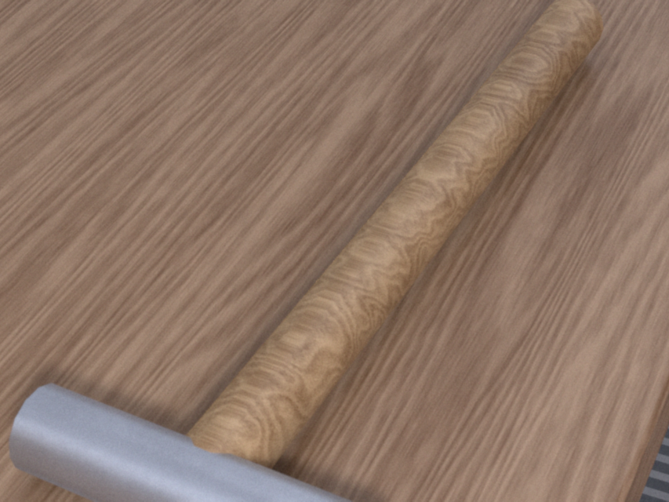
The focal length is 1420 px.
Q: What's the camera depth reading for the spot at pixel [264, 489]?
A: ~37.4 centimeters
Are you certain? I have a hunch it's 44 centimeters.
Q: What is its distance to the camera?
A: ~37.4 centimeters
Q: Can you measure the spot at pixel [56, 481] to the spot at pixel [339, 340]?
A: ~9.3 centimeters
